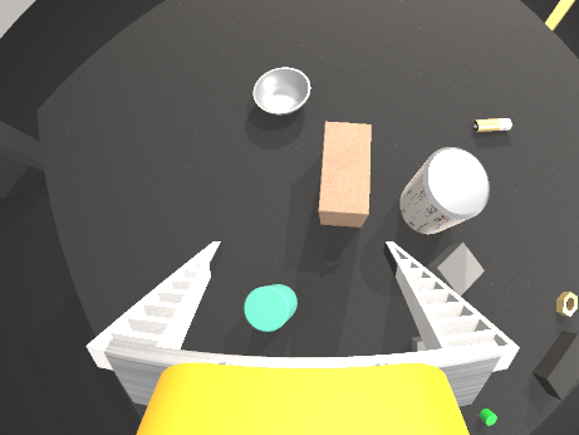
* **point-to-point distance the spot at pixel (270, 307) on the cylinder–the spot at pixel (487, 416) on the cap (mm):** 330
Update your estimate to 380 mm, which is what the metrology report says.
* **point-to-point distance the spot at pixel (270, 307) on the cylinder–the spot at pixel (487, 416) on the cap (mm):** 380
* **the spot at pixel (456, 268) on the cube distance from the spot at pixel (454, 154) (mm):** 148
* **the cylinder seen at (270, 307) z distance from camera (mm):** 327
